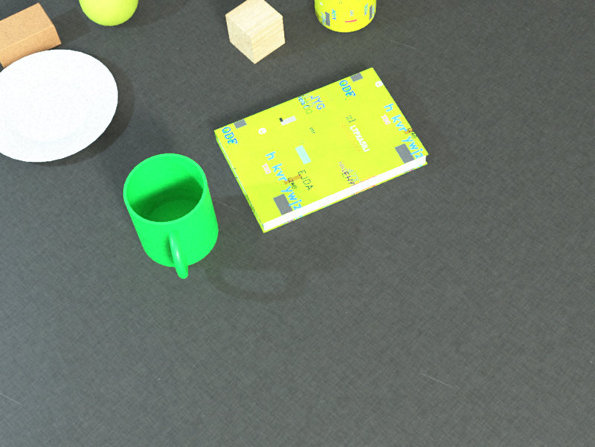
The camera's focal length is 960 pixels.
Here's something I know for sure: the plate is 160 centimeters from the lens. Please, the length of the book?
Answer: 28.4 centimeters end to end.
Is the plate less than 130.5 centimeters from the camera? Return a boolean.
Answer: False
